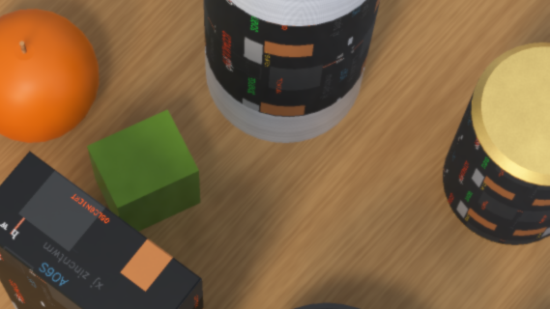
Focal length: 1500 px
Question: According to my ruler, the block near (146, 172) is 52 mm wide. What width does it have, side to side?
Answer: 52 mm

